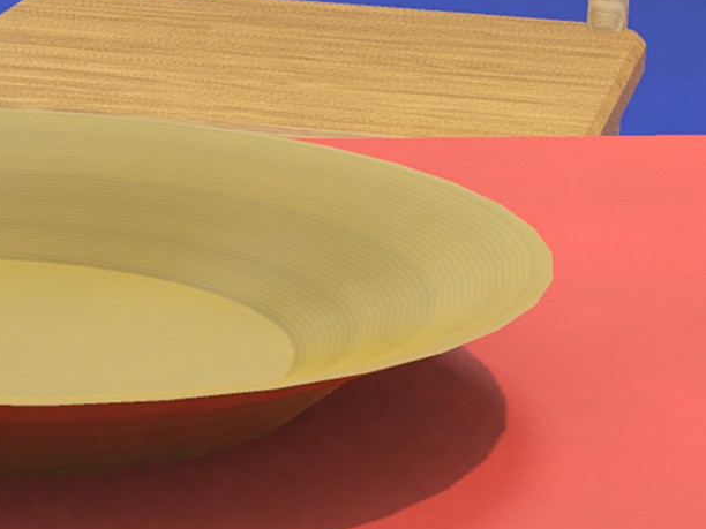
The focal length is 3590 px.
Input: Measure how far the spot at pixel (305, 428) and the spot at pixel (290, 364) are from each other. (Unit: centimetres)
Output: 1.6
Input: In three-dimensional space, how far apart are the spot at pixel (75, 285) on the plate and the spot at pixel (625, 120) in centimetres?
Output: 388.7
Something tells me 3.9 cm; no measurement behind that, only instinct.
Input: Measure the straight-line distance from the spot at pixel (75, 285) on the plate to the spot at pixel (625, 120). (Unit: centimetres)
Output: 388.7
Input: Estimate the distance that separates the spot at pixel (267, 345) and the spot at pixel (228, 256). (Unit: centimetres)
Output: 3.5
